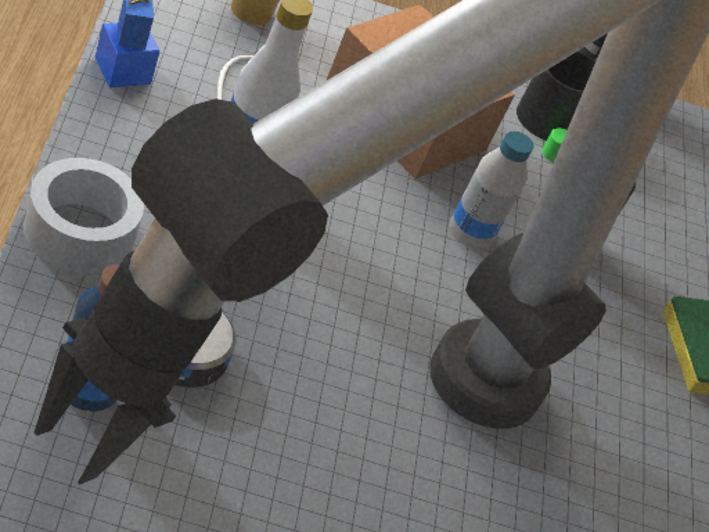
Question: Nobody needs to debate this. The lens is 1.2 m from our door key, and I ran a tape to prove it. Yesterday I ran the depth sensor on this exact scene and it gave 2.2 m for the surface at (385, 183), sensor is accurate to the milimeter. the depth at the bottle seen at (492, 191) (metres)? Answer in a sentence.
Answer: That's 2.09 m.

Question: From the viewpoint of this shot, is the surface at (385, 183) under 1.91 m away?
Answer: No.

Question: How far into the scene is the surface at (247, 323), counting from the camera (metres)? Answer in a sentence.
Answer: The camera is 1.94 m from the surface at (247, 323).

